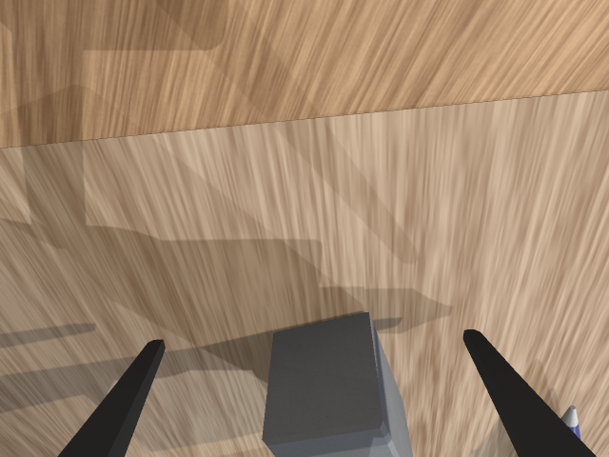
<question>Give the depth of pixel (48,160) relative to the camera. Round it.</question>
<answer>Roughly 11 cm.</answer>
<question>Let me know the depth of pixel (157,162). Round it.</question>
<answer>It's roughly 11 cm from the lens.</answer>
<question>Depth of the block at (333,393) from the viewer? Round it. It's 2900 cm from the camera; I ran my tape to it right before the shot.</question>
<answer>That 2900 cm doesn't fit this picture. I'd estimate 13 cm.</answer>
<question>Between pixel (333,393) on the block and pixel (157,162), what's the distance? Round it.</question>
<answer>8 cm</answer>
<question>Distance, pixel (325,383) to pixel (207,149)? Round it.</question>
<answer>Looks like 8 cm.</answer>
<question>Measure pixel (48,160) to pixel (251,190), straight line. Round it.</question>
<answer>Around 6 cm, point to point.</answer>
